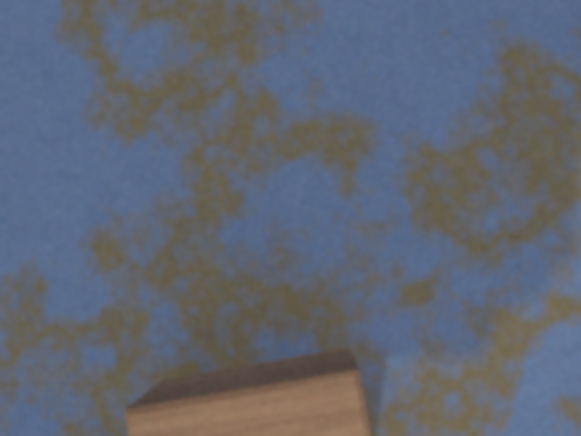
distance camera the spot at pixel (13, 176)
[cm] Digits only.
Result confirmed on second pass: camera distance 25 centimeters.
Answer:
25
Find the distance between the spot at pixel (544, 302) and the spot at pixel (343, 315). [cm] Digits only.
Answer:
5.3
